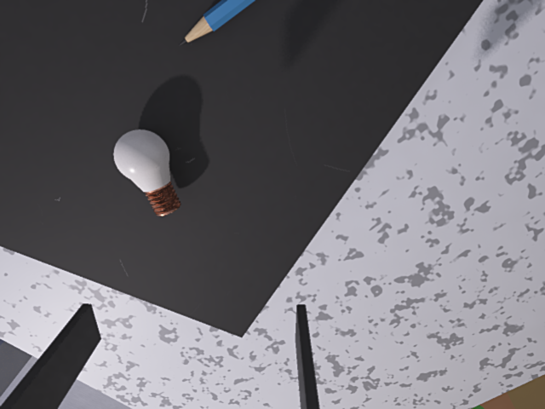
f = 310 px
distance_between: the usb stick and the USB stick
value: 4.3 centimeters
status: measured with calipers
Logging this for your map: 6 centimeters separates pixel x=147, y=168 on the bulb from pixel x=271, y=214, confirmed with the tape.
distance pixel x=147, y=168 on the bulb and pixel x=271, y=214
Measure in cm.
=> 6 cm
